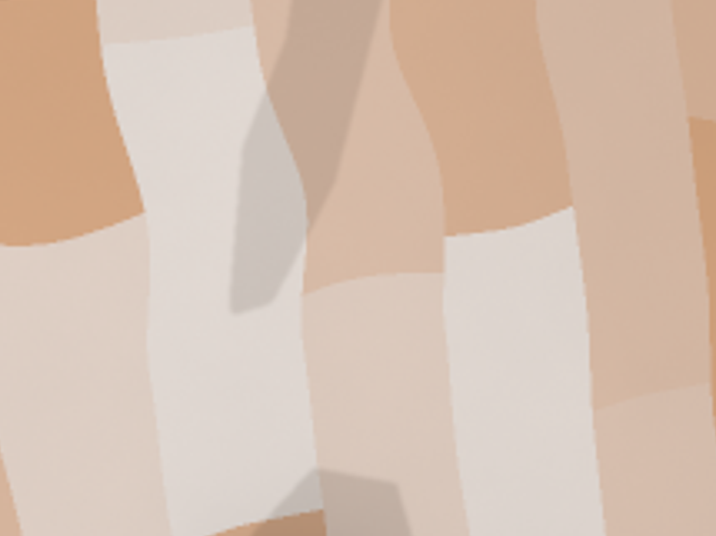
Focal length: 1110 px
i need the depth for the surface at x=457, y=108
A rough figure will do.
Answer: 0.19 metres.
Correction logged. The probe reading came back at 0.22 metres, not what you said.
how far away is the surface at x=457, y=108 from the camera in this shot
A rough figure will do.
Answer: 0.22 metres.
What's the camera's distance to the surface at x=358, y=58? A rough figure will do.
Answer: 0.22 metres.
